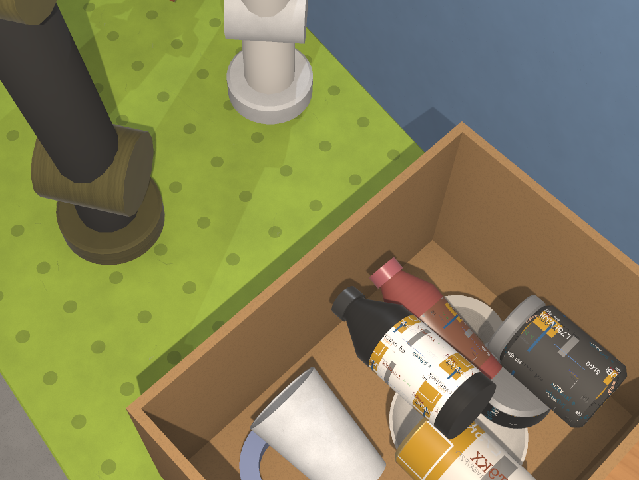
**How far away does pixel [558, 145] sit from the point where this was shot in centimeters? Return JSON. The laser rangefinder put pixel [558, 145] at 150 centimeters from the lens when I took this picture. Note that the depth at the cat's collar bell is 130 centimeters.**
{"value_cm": 150}

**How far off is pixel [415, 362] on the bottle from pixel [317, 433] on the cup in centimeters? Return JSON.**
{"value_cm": 14}

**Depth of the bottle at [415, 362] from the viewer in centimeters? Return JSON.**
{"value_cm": 82.7}

